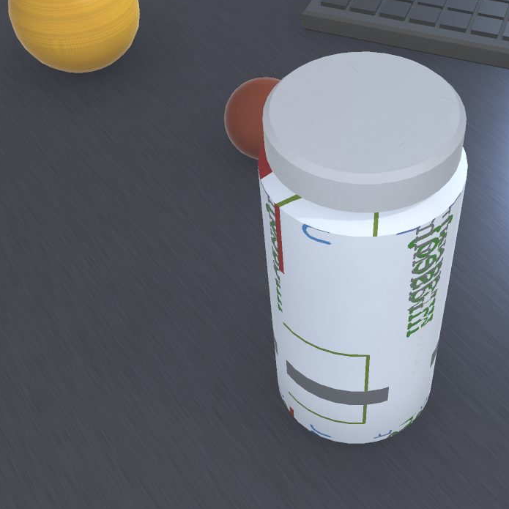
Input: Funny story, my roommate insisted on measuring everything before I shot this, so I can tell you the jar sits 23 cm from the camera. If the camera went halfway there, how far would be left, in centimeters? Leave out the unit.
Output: 11.5
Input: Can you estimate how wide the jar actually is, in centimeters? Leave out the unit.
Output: 6
